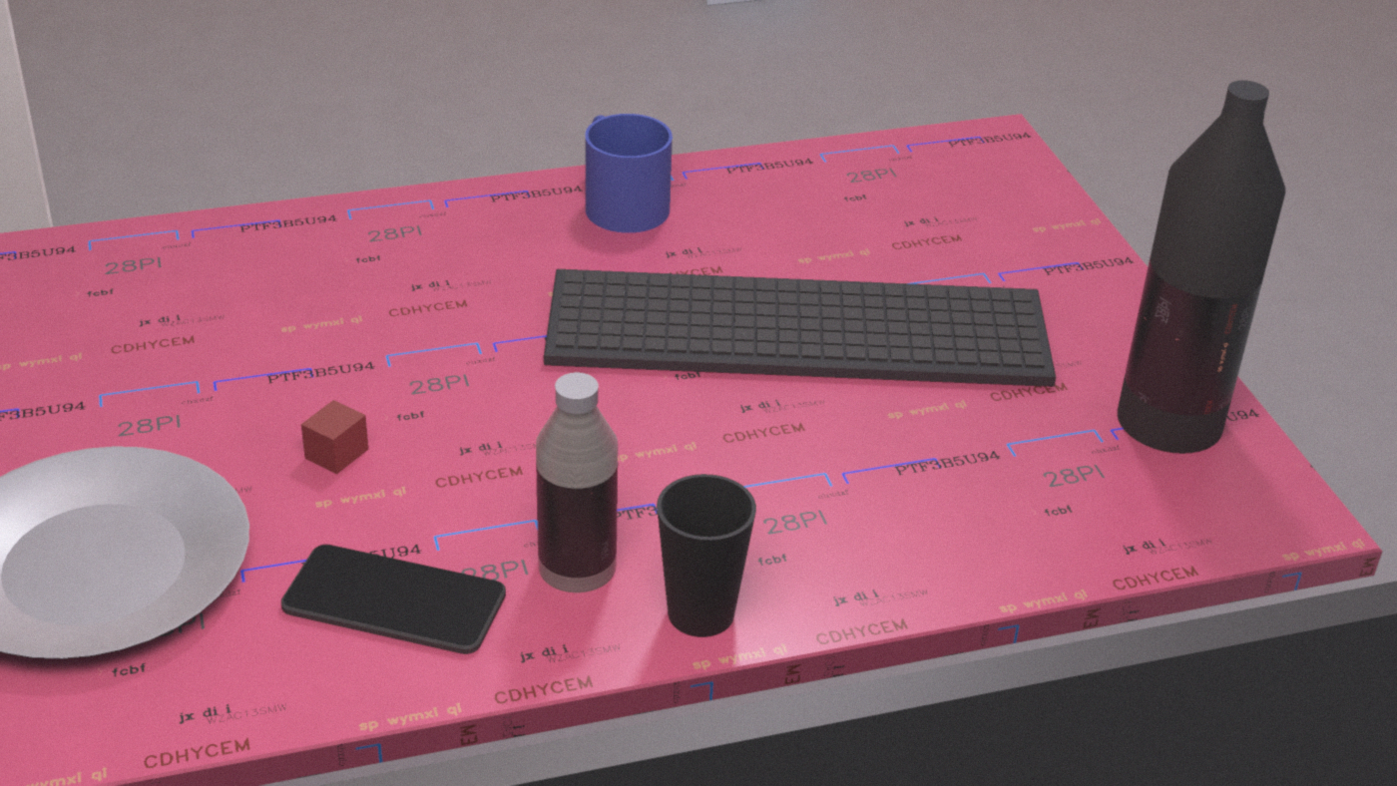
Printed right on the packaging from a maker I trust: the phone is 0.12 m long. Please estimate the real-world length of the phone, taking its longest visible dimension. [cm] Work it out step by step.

True size = 12.0 cm (as stated)
There's nothing to calculate: the length is 12.0 cm.
